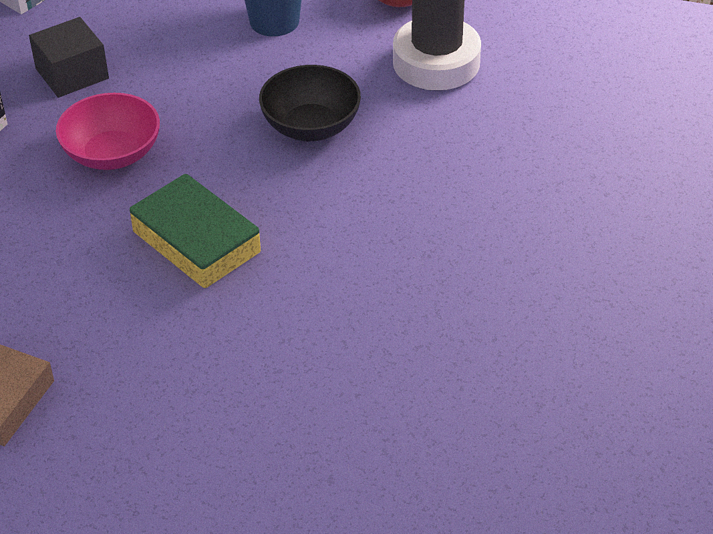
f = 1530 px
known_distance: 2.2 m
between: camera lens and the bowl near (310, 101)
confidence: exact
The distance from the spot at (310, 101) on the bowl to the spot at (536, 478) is 0.71 m.
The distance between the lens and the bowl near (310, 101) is 2.2 m.
